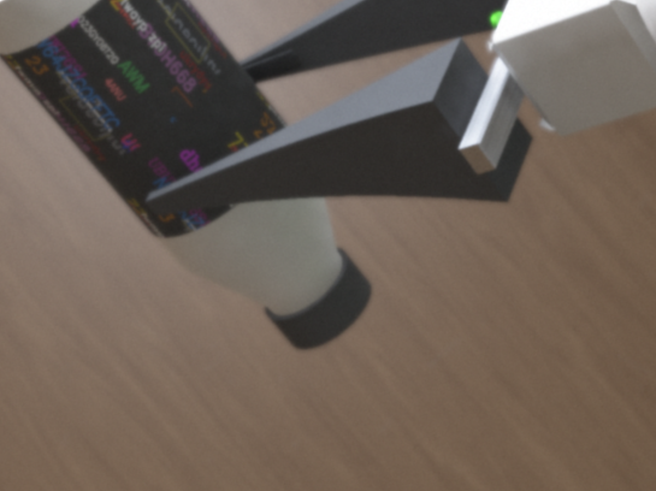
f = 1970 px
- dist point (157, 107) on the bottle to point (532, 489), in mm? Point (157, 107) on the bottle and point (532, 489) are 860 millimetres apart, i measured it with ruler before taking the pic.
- 860 millimetres
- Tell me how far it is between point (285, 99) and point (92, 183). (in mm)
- 138 millimetres
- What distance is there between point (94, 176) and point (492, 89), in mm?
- 916 millimetres
